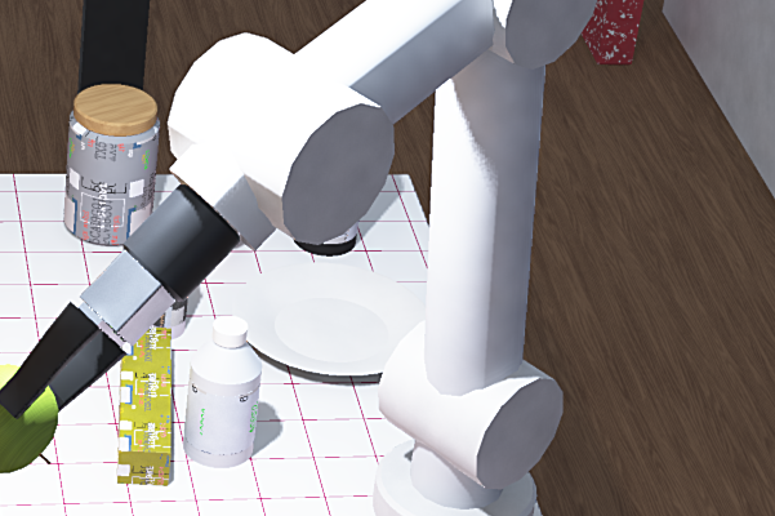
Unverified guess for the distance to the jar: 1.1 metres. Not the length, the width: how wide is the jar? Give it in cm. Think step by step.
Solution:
Distance from the camera ≈ 254.3 cm
Endpoints: (68, 162), (155, 167)
Size in the image = √((155 - 68)² + (167 - 162)²) = 87 px
Focal length ≈ 2600 px
True size = distance from the camera × size in the image / focal length = 254.3 × 87 / 2600 = 8.5 cm
